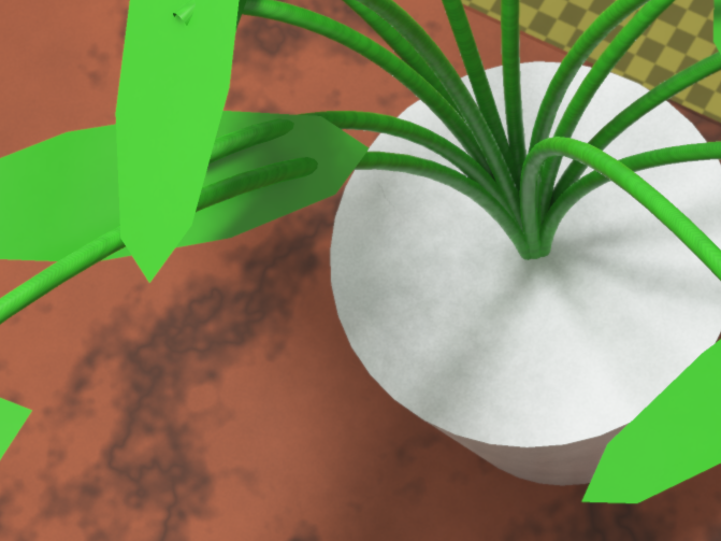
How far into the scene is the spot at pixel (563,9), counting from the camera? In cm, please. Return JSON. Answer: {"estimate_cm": 147.7}
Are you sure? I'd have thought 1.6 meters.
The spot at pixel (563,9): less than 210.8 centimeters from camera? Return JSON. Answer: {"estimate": true}
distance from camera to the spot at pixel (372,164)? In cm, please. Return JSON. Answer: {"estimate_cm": 50}
